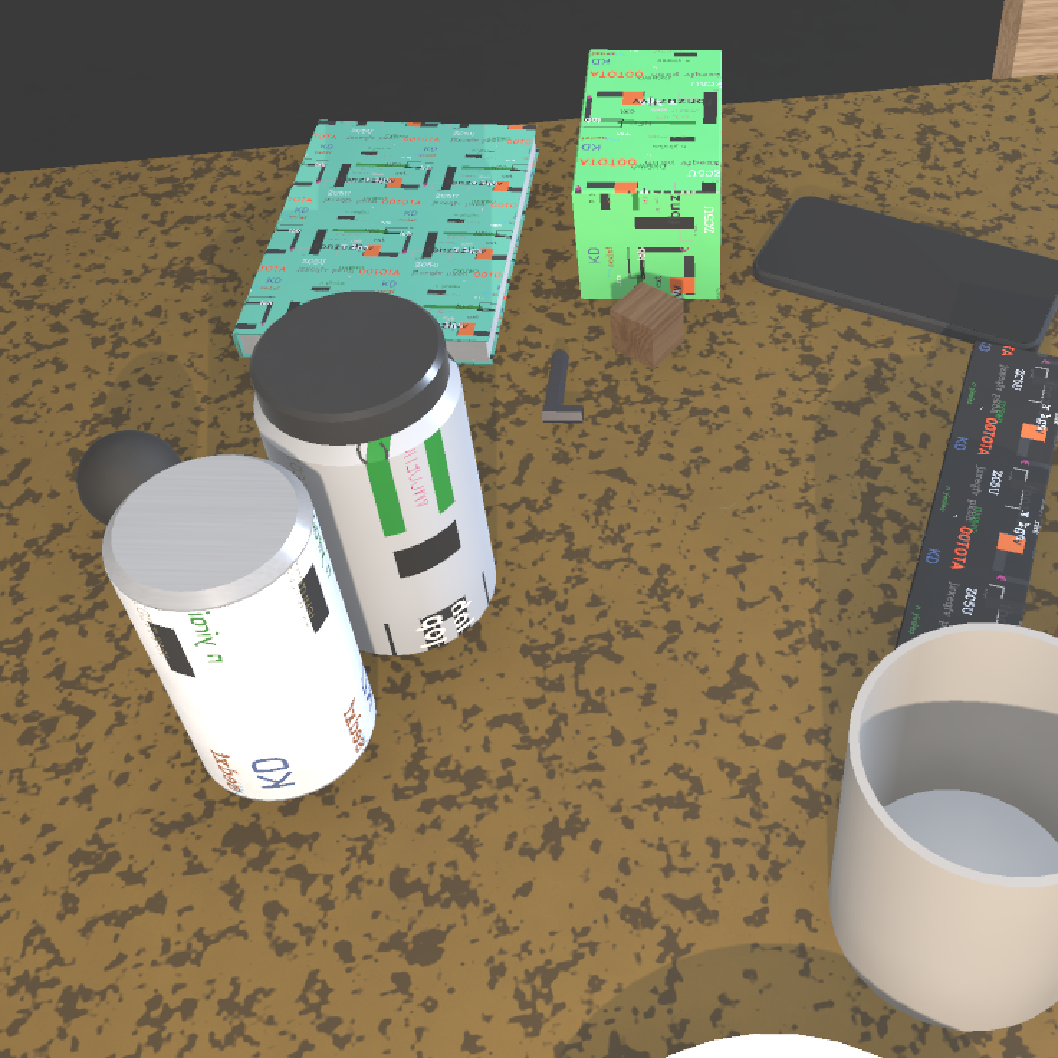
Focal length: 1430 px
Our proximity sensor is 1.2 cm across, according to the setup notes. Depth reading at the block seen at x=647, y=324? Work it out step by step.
Actual size: about 3.8 cm
Edge pixels: (613, 307), (682, 341)
Size in the image = sqrt((682 - 613)^2 + (341 - 307)^2) = 77 px
Distance = focal length * actual size / size in the image = 1430 * 3.8 / 77 = 70.6 cm
